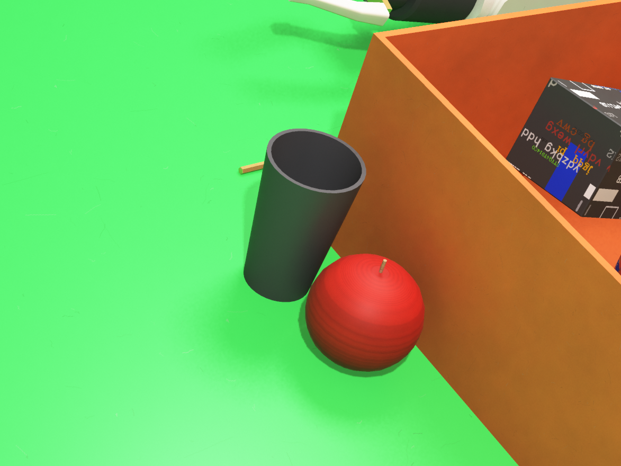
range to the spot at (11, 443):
1.023 meters
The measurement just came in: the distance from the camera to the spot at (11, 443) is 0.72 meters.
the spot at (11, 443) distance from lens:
0.72 meters
